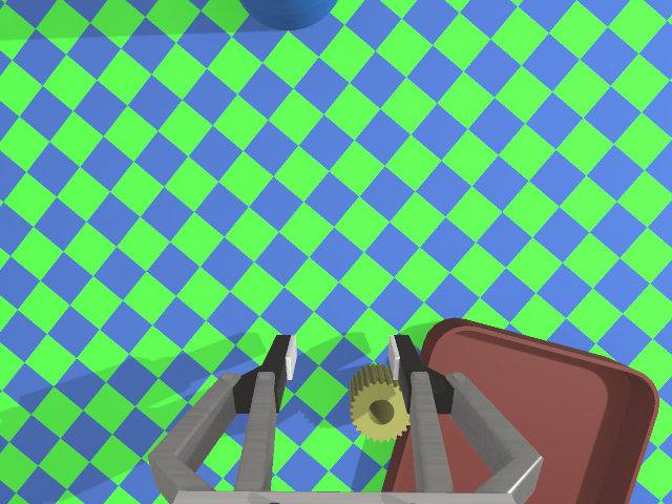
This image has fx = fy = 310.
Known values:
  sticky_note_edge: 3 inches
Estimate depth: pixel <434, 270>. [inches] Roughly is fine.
The depth is 7 inches.
